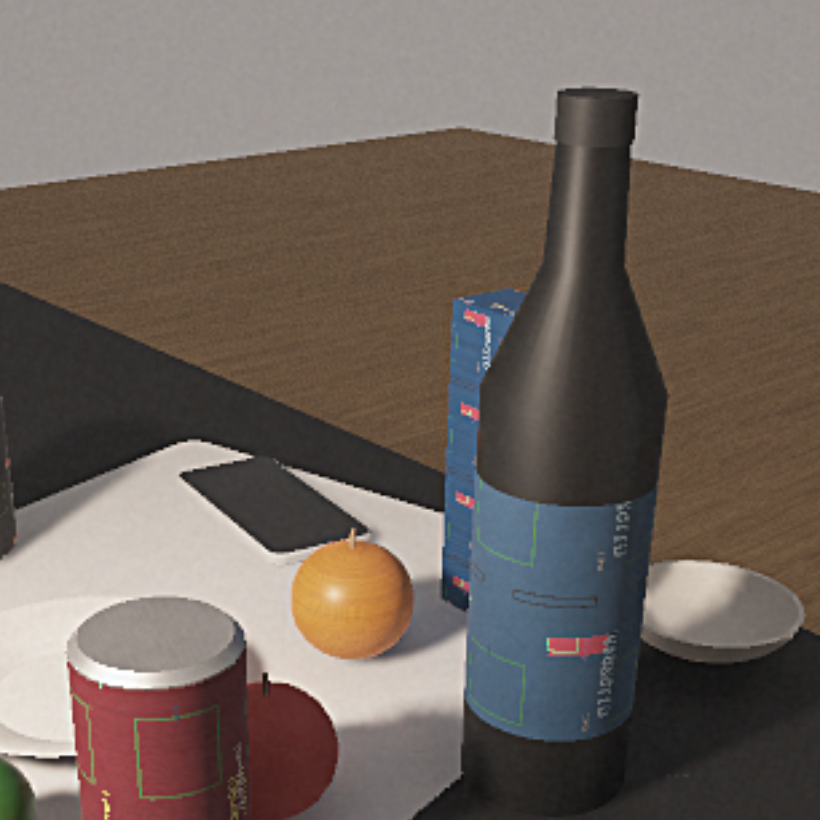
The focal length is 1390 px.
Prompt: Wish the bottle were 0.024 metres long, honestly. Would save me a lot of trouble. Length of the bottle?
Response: The longest visible dimension of the bottle is 0.303 metres.

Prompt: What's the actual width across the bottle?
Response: For the bottle, the width is 0.073 metres.

